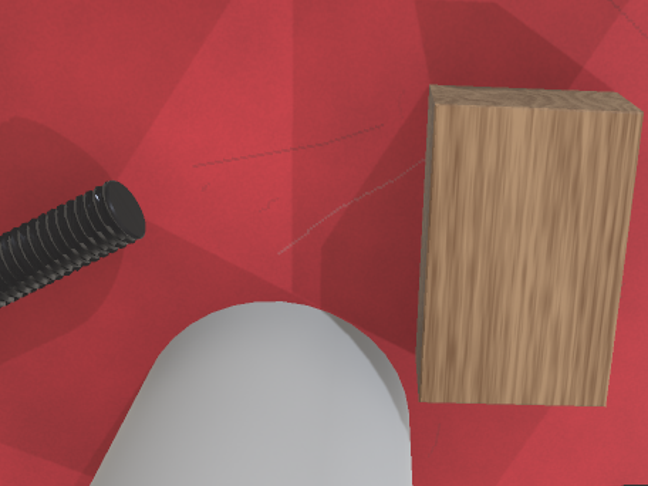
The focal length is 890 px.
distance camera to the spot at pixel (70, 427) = 10 in
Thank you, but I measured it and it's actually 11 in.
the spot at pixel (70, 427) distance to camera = 11 in
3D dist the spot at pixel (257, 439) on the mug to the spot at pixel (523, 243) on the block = 3 in
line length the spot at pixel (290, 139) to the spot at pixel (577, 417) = 5 in
